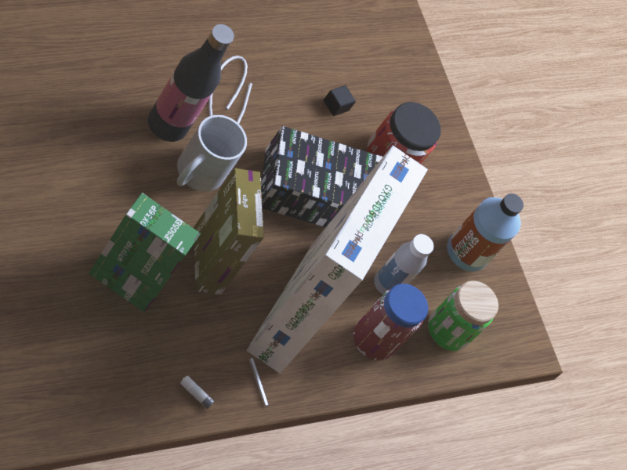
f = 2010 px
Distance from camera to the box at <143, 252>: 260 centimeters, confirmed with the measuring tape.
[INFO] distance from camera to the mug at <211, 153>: 275 centimeters
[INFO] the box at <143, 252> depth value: 260 centimeters
